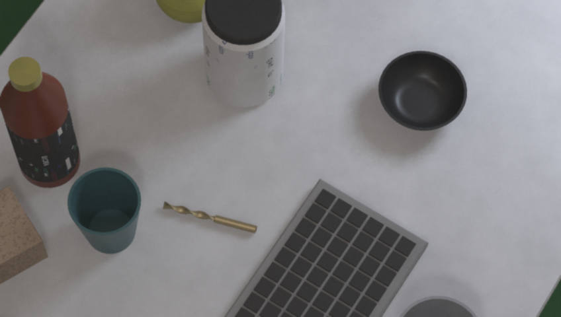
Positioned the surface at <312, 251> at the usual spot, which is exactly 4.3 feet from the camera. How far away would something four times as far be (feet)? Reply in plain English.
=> That would be 17.2 feet.
